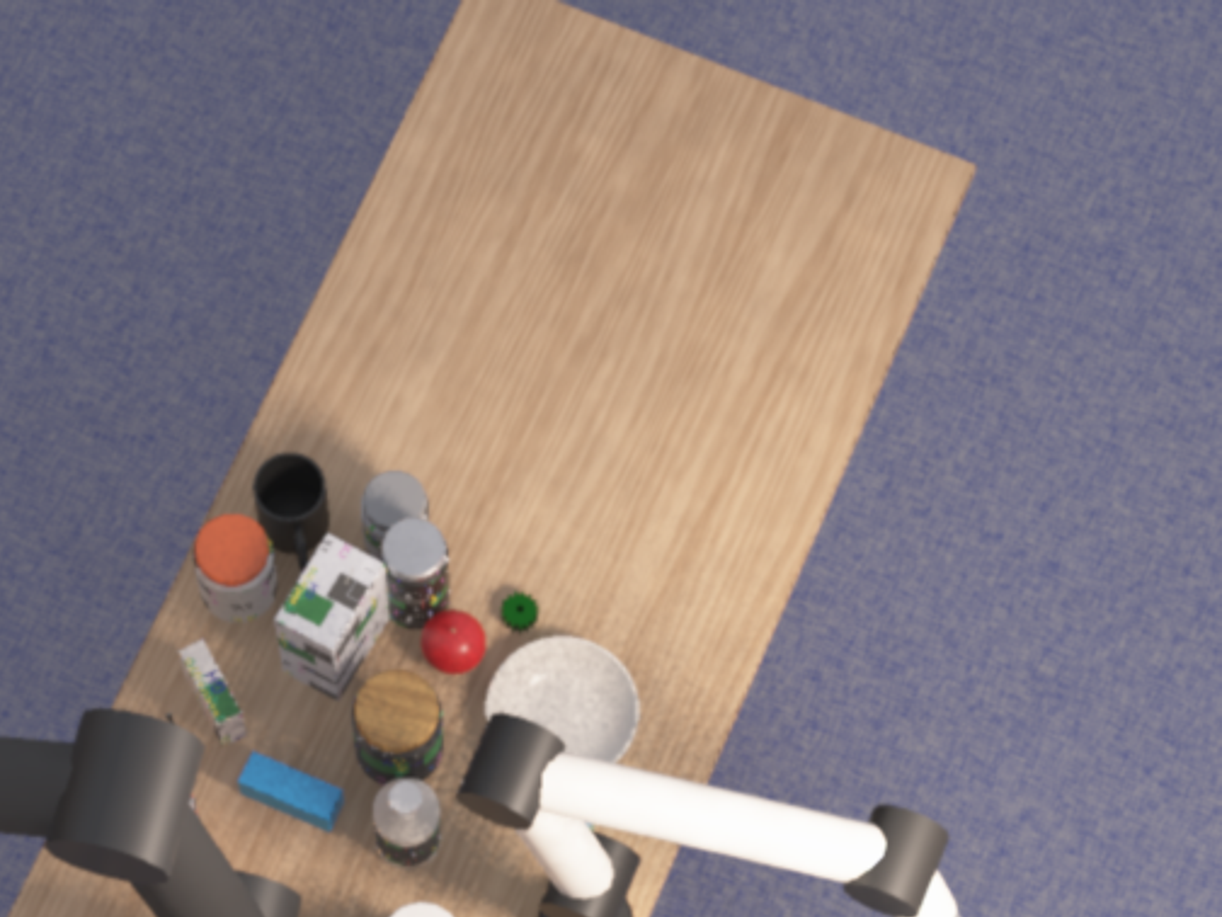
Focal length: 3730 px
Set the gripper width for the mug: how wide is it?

Approx. 0.2 ft

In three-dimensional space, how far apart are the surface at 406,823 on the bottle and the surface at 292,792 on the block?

Approx. 0.5 ft

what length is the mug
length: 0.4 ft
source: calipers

0.4 ft

